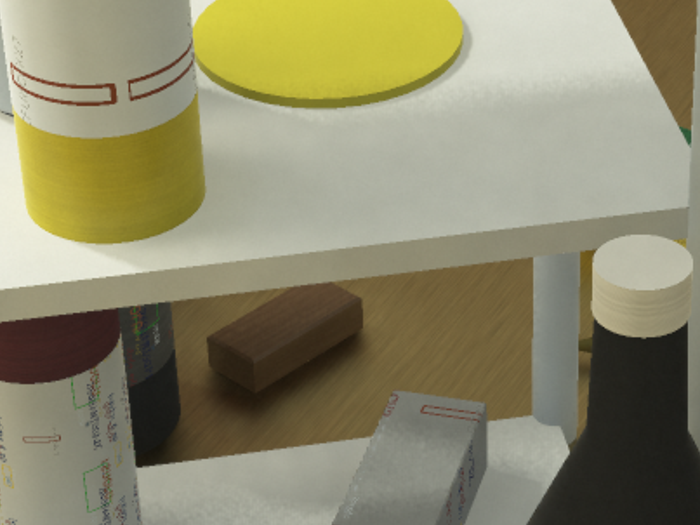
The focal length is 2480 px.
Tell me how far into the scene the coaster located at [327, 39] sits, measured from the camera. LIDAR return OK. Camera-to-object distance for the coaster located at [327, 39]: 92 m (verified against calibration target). That 92 m doesn't fit this picture. I'd estimate 91.6 cm.
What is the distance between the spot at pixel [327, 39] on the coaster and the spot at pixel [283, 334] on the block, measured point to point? around 30.7 cm
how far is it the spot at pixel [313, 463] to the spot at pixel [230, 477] around 3.8 cm
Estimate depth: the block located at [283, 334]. around 119.9 cm
